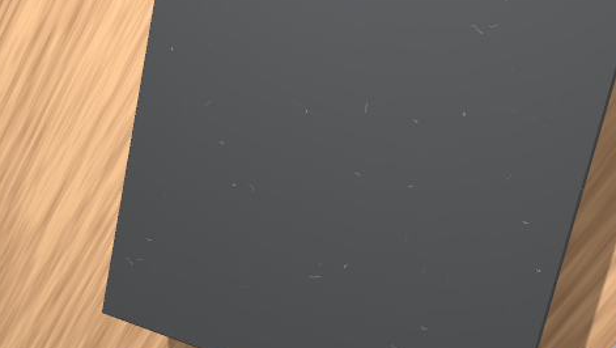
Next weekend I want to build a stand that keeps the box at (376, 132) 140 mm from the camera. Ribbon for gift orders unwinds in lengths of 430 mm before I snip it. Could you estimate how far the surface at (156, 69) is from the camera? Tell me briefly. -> The z-distance from the camera to the surface at (156, 69) is 211 mm.
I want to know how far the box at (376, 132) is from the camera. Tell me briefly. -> The box at (376, 132) has a depth from the camera of 188 mm.
